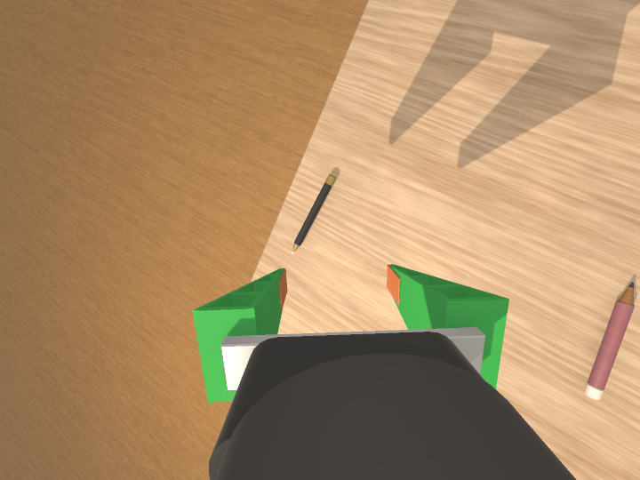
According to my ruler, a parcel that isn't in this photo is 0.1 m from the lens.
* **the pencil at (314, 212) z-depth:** 0.267 m
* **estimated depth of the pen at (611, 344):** 0.195 m
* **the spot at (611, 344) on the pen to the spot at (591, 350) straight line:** 0.015 m
